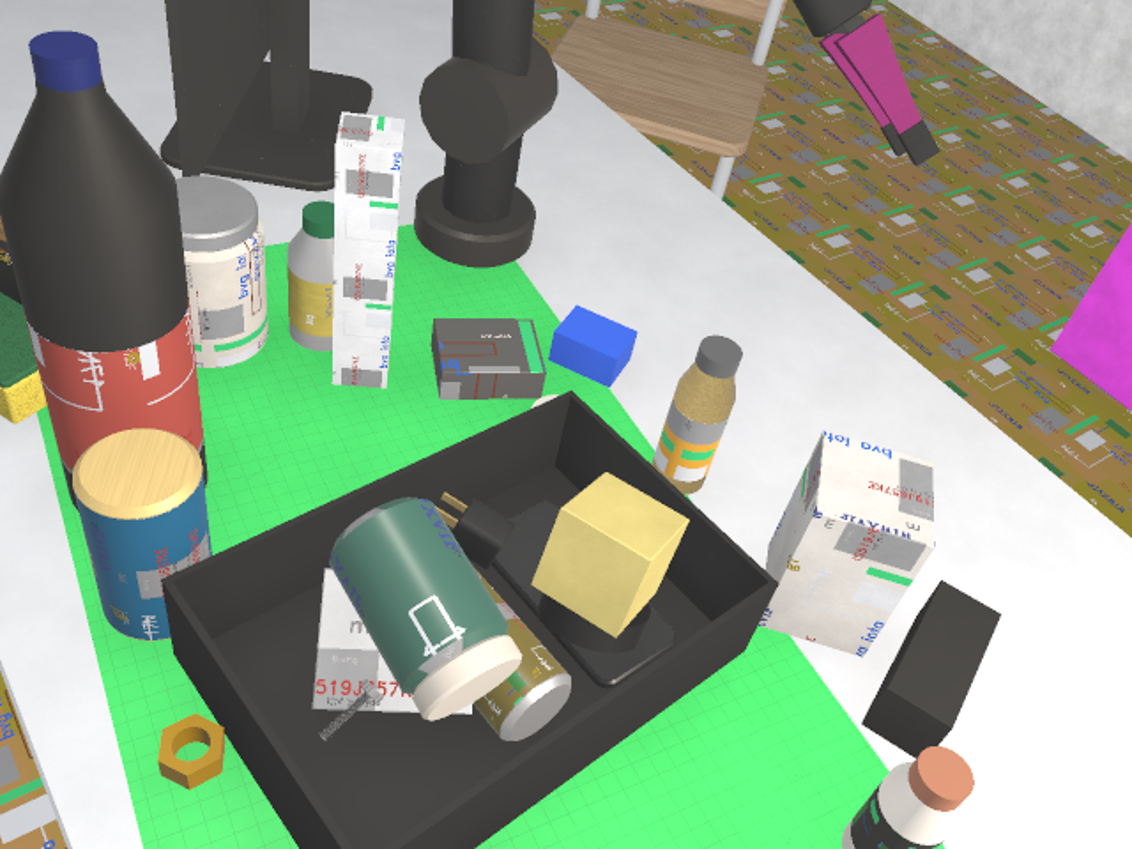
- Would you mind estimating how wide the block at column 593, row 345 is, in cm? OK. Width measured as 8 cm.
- 8 cm
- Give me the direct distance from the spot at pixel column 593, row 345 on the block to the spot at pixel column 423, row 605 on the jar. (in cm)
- 46.5 cm
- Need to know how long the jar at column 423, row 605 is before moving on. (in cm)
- 14.8 cm
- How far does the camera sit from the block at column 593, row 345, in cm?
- 109.7 cm
